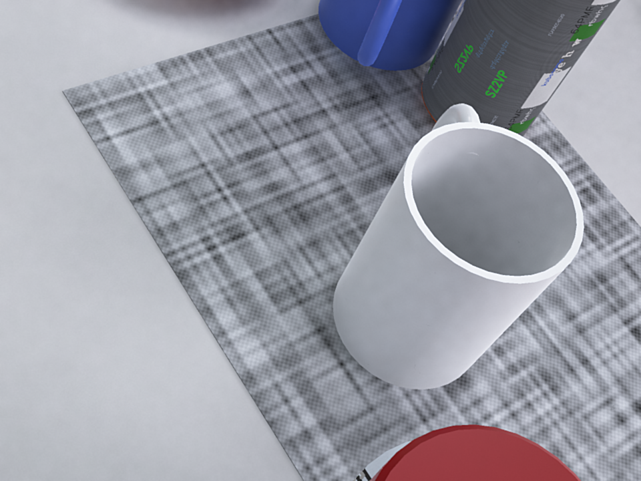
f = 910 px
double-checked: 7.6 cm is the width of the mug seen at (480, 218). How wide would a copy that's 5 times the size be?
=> Going by the figure you gave, it's 38 cm.
